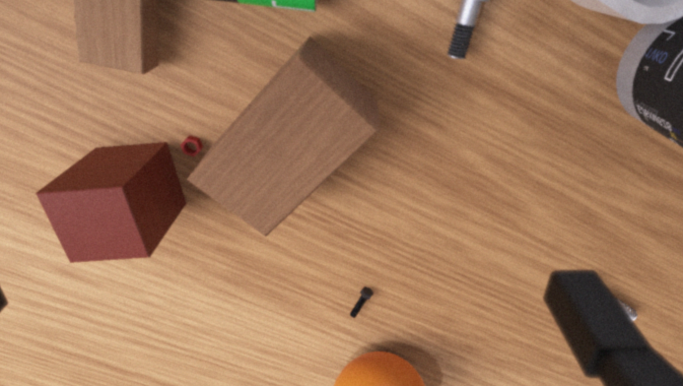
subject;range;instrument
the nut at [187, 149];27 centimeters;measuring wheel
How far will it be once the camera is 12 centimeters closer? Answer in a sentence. It works out to 15 centimeters.
